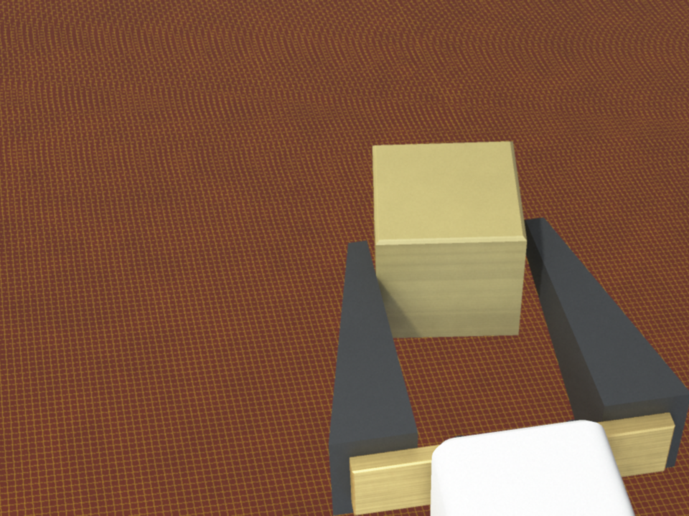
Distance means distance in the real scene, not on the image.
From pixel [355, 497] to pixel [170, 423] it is 50.1 in.
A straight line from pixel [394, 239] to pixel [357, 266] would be 0.8 in long.
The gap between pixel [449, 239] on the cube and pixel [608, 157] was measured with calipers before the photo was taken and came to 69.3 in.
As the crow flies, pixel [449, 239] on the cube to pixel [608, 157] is 69.3 in.
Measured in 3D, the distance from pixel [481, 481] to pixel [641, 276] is 63.4 in.
